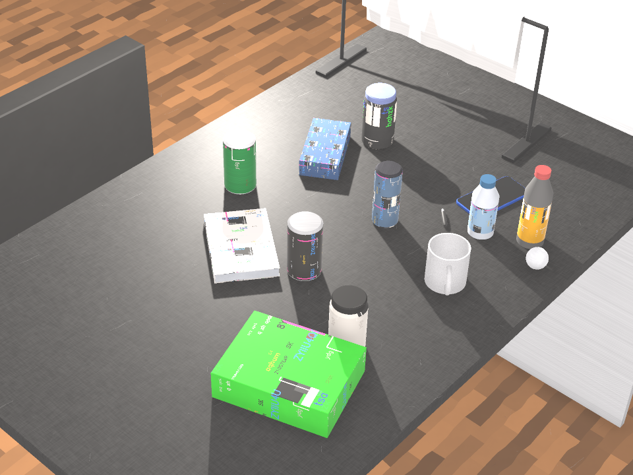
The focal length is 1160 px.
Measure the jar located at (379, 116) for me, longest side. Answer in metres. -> 0.14
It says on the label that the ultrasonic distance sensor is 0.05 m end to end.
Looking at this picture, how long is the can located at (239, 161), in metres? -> 0.13
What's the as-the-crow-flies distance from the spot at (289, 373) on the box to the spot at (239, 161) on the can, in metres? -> 0.56
